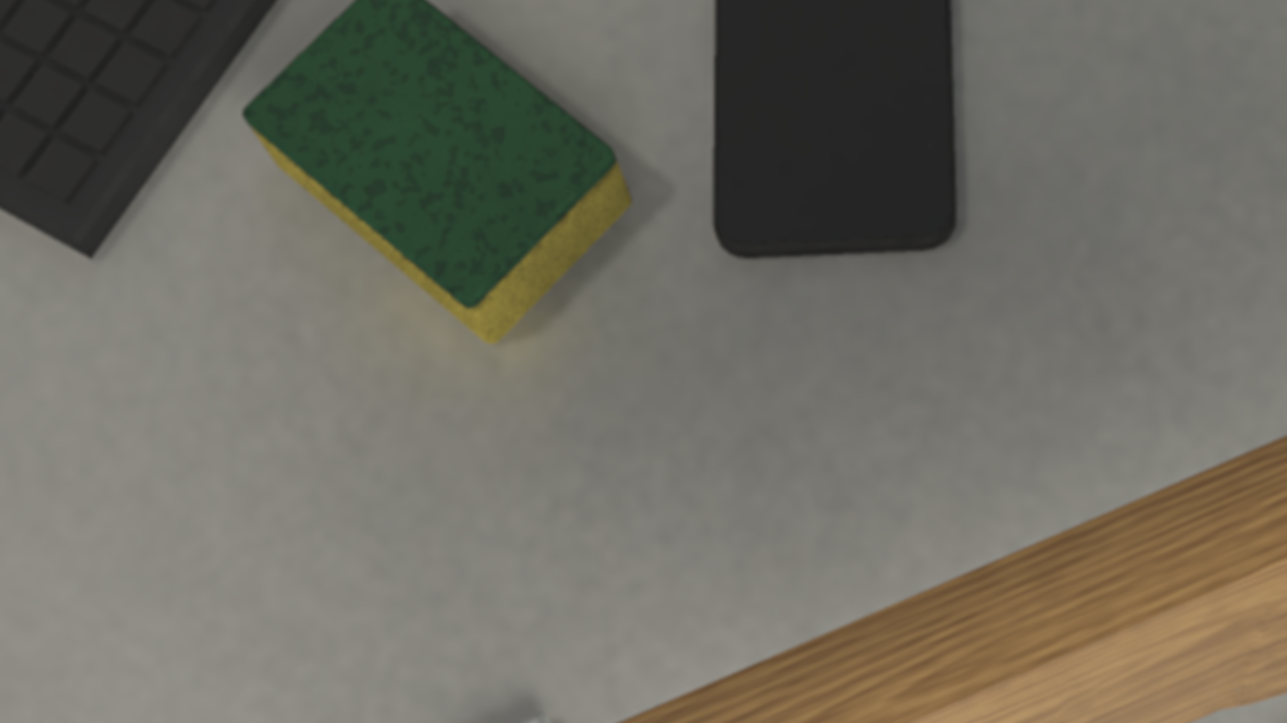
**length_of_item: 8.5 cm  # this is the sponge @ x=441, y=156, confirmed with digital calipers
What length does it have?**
8.5 cm

